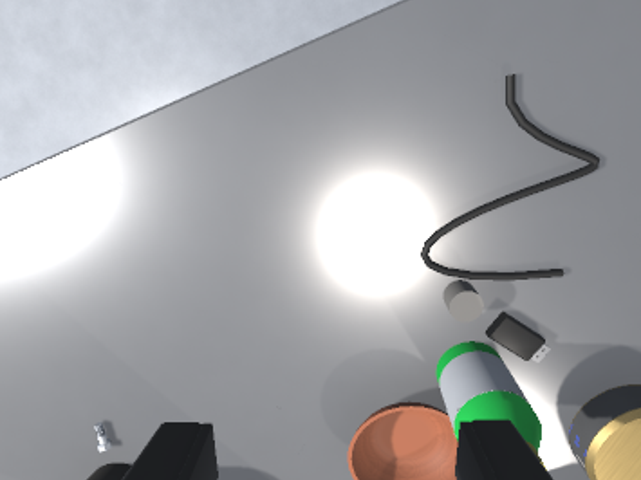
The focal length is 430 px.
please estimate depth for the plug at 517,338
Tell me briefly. Estimated at 29.6 cm.
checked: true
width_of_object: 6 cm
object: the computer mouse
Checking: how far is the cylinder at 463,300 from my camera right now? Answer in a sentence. That's 28 cm.
